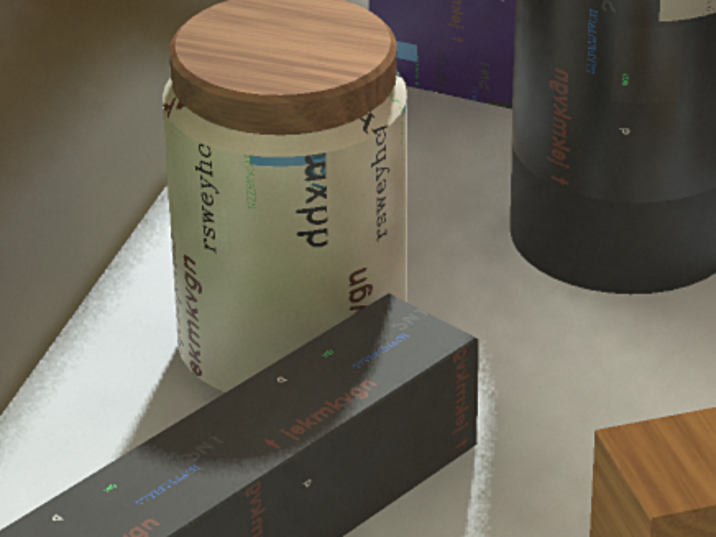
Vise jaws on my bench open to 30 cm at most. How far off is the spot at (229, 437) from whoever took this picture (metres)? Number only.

0.793

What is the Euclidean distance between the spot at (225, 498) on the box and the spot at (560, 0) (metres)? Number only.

0.229

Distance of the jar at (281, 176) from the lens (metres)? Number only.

0.824

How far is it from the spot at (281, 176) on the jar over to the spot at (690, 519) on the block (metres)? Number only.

0.175

